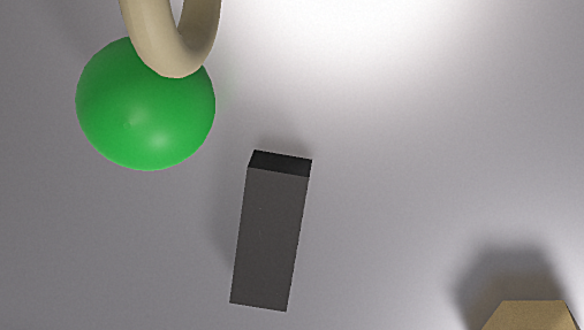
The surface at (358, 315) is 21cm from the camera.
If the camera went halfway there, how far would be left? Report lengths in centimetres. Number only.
10.5
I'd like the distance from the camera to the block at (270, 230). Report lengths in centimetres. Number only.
18.9
